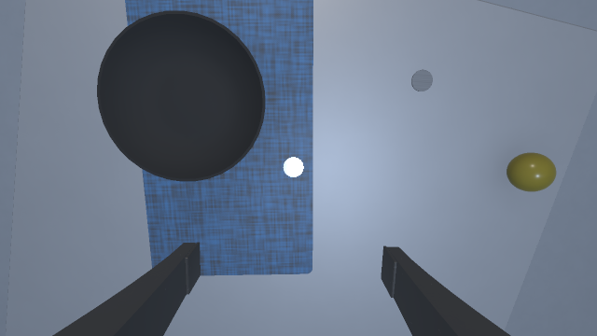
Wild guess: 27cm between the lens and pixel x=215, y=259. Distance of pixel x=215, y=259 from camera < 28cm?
no
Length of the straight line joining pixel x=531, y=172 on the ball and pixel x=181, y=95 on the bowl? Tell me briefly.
Looks like 40cm.
